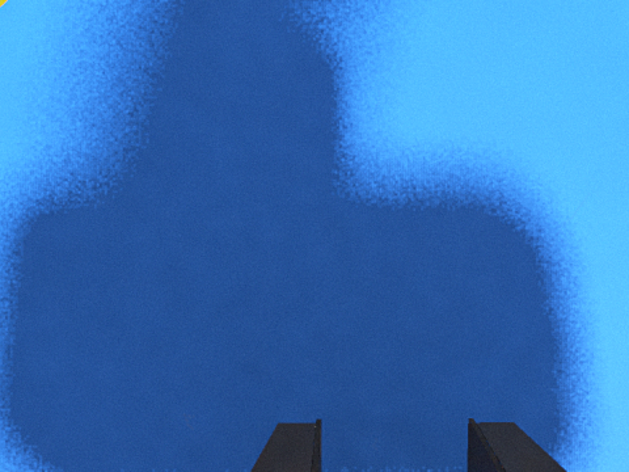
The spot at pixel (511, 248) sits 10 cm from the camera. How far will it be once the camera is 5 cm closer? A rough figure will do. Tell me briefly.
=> Going by the figure you gave, it's 5 cm.
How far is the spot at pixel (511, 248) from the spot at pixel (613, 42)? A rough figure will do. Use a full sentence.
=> From the spot at pixel (511, 248) to the spot at pixel (613, 42) it is 6 cm.
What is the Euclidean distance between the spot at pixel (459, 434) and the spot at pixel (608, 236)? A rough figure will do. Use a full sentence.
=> The 3D distance between the spot at pixel (459, 434) and the spot at pixel (608, 236) comes to 5 cm.
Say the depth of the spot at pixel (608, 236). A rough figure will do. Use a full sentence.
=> The distance from the camera to the spot at pixel (608, 236) is 10 cm.
